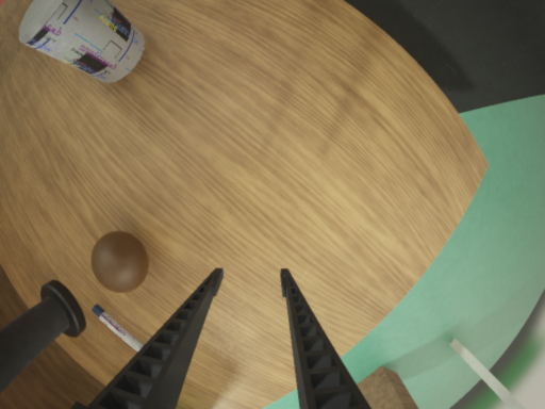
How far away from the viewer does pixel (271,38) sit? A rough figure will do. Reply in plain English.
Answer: The z-distance from the camera to pixel (271,38) is 7 in.
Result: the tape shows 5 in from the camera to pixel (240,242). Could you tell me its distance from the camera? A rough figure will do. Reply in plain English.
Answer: The depth of pixel (240,242) is 5 in.
